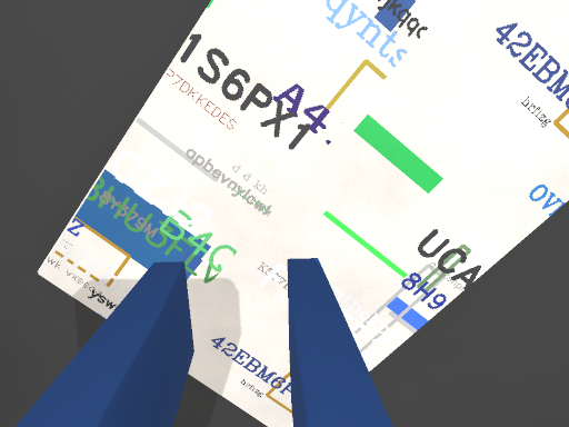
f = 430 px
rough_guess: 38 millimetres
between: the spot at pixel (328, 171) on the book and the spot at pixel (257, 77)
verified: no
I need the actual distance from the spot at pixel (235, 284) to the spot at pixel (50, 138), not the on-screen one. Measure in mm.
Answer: 105 mm
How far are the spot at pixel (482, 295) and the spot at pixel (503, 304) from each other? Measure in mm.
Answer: 11 mm
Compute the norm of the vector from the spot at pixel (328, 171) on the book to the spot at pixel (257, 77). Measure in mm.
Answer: 47 mm
